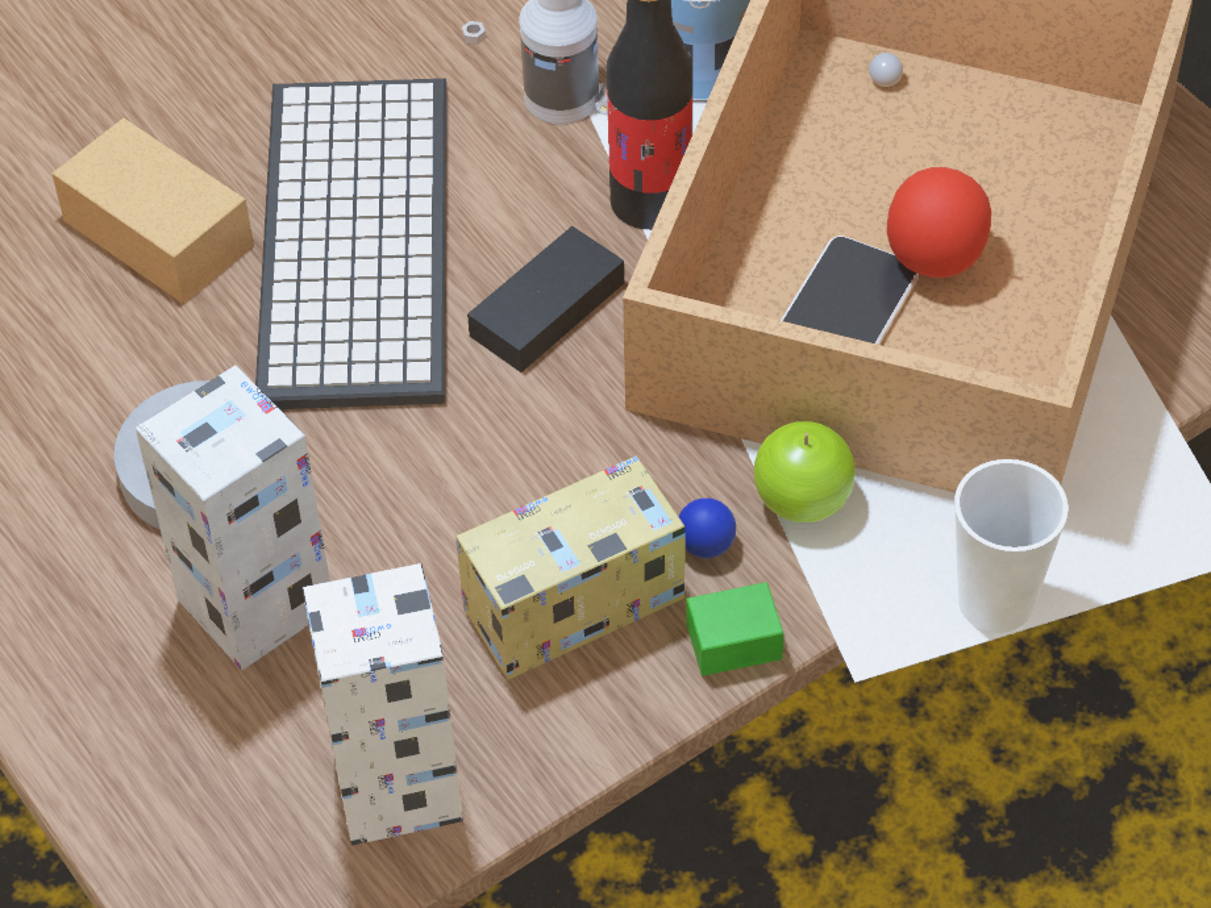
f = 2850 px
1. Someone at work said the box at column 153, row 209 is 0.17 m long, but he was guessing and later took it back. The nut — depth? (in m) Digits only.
2.18
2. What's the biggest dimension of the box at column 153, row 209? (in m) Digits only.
0.14
